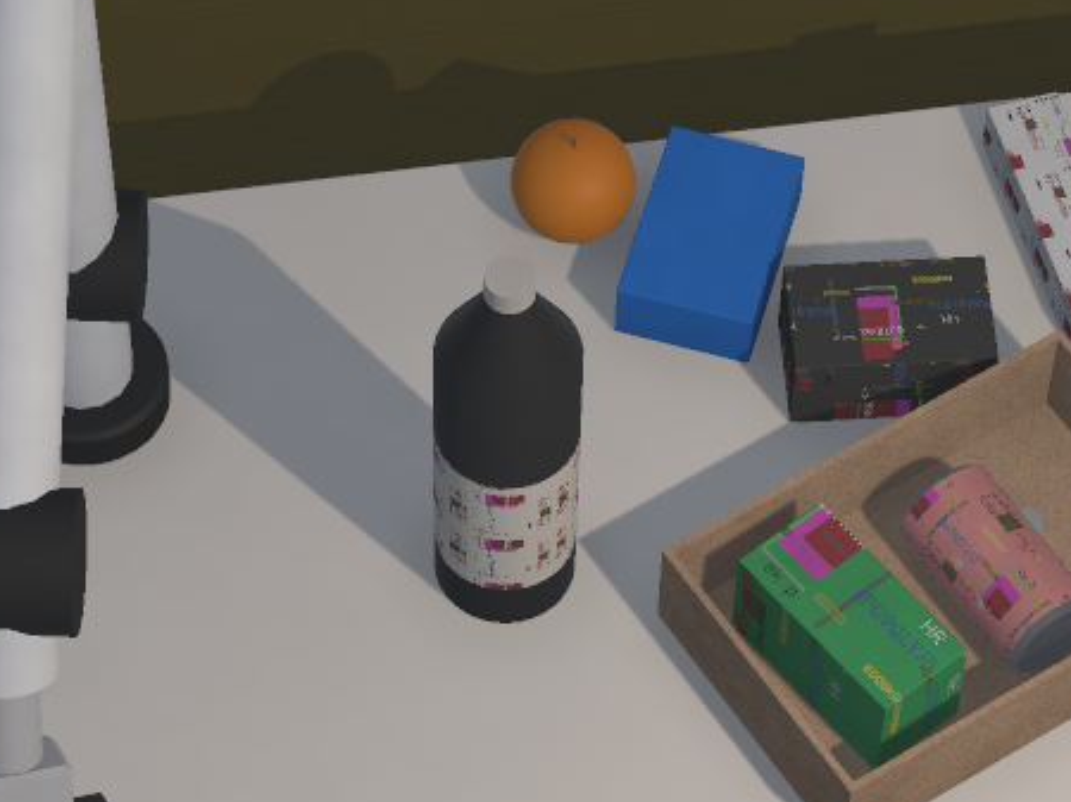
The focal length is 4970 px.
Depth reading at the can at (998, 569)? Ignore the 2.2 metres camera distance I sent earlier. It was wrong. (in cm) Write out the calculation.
Real span ≈ 6.4 cm
Edge pixels: (957, 601), (1039, 535)
Apparent span = √((1039 - 957)² + (601 - 535)²) = 105 px
Distance = focal length · real span / apparent span = 4970 · 6.4 / 105 = 302.9 cm
